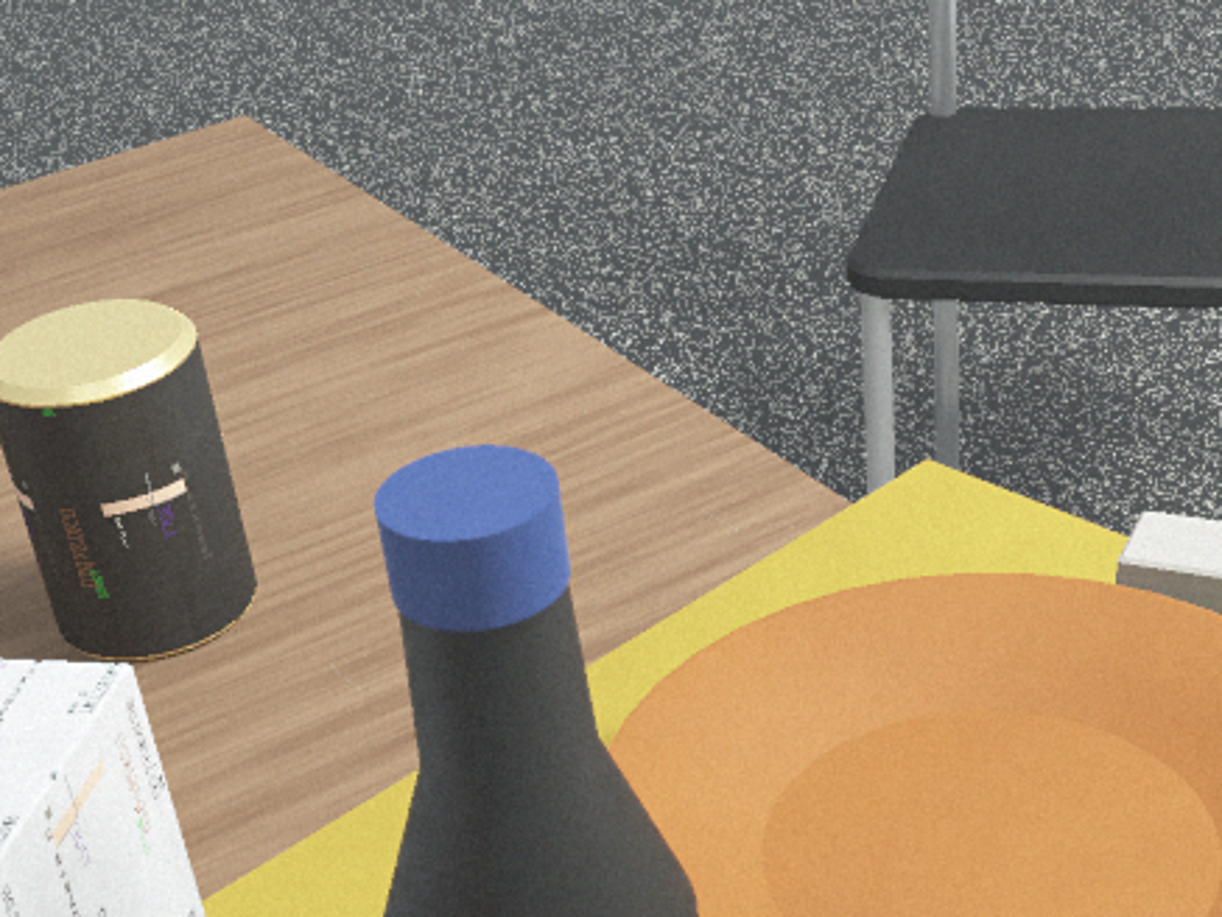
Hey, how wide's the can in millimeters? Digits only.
71
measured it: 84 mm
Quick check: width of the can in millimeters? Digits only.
84
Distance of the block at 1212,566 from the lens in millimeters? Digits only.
755
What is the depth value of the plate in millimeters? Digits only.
697
